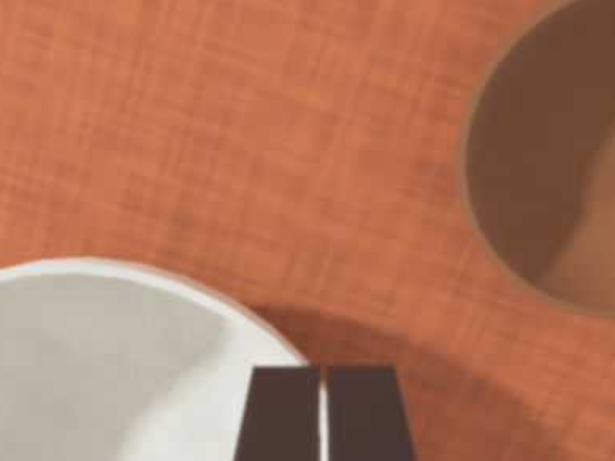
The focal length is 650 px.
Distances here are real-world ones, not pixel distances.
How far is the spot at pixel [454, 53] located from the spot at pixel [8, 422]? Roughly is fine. About 20 cm apart.
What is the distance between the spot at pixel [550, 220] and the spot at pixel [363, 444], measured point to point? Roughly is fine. They're about 14 cm apart.
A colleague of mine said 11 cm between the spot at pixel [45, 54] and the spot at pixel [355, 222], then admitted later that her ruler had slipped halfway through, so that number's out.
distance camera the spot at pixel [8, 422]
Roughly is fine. That's 24 cm.
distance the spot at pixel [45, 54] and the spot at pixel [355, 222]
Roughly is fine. About 12 cm.
